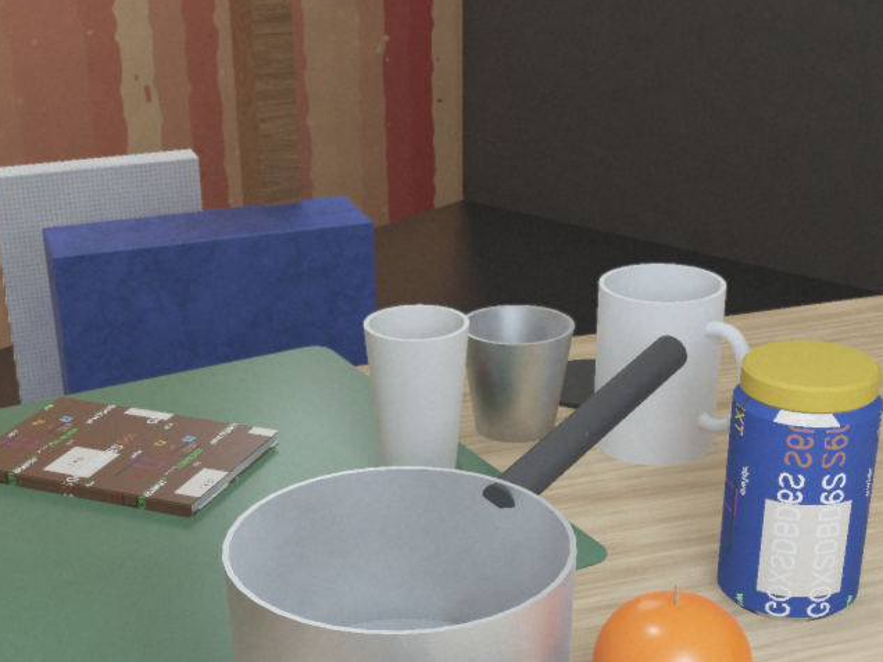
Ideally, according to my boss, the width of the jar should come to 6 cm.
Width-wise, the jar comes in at 8 cm.
